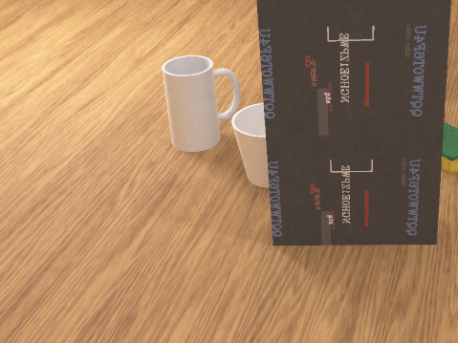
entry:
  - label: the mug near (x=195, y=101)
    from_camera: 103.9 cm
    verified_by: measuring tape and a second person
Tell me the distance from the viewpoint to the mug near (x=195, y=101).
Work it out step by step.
Depth ≈ 103.9 cm (as stated)
So the depth is 103.9 cm.
